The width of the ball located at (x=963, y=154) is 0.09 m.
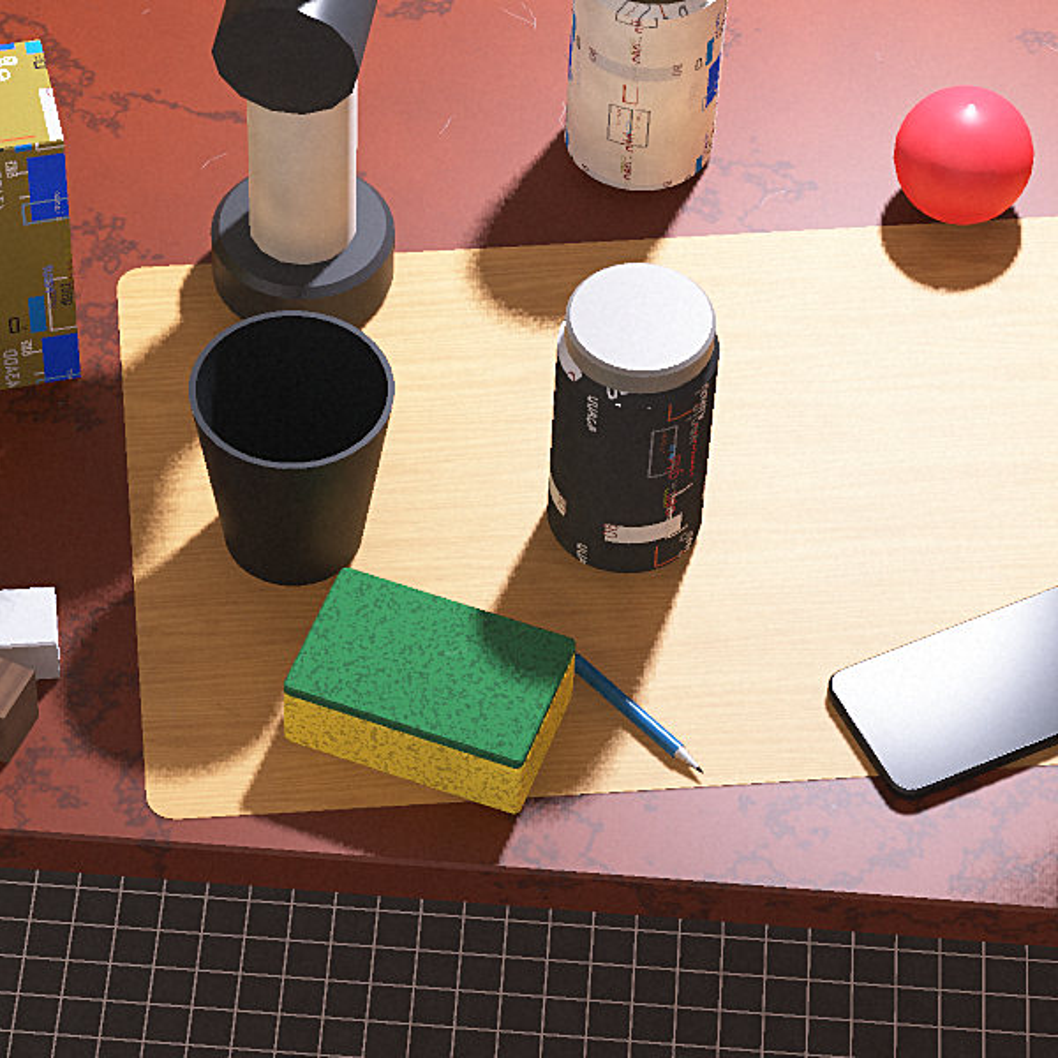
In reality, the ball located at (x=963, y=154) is 0.09 m wide.
